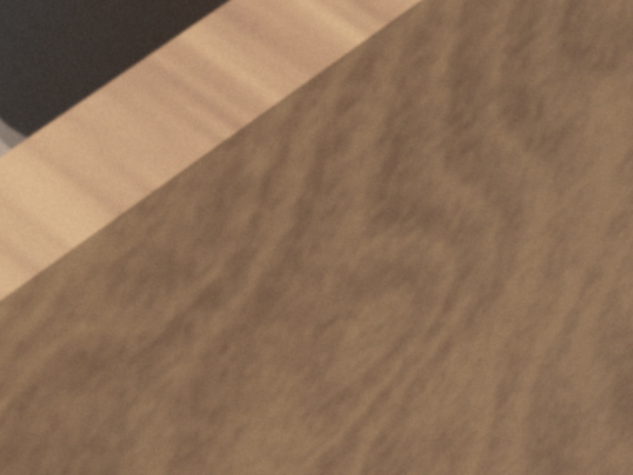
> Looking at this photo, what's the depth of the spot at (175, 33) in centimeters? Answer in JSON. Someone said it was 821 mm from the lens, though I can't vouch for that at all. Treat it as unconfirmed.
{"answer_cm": 60}
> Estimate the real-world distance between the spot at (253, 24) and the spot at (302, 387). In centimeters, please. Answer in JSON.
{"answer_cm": 7.5}
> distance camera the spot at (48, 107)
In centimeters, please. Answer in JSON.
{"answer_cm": 60.9}
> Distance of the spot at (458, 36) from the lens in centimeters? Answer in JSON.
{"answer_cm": 45.9}
